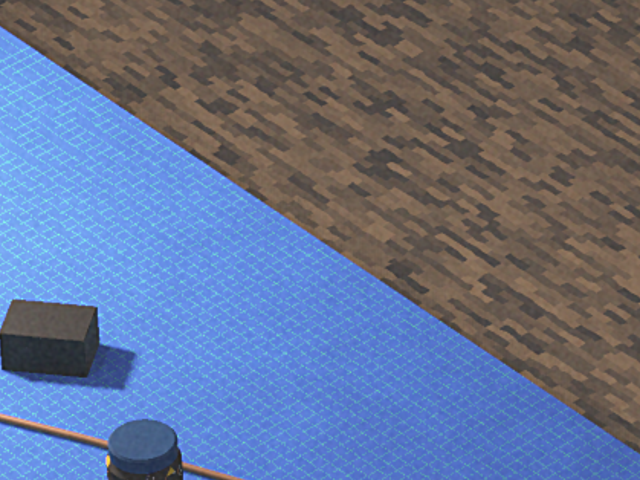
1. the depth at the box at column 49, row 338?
roughly 5.3 m
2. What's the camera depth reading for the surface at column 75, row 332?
roughly 5.3 m
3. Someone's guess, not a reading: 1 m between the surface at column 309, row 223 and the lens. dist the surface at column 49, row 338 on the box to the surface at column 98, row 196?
roughly 0.26 m
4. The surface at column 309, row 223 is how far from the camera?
roughly 6.54 m
